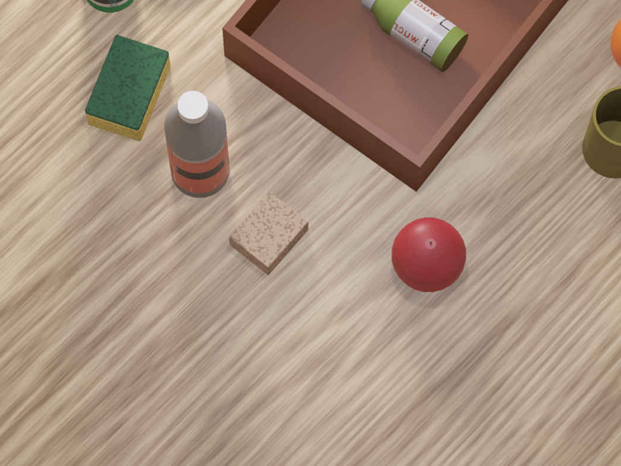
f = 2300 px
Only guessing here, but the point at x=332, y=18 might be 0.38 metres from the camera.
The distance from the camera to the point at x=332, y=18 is 2.52 metres.
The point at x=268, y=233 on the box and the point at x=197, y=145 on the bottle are 0.14 metres apart.
